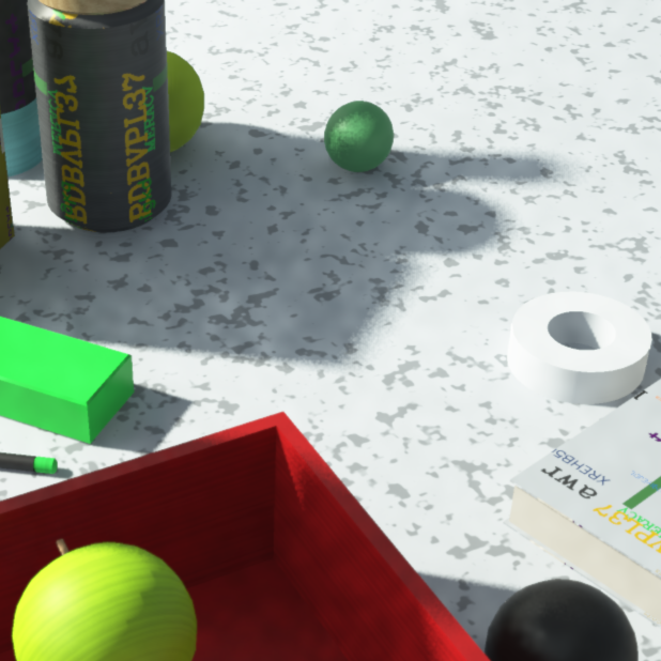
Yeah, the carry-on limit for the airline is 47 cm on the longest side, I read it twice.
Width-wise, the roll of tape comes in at 6 cm.
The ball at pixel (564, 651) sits 53 cm from the camera.
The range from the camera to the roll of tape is 69 cm.
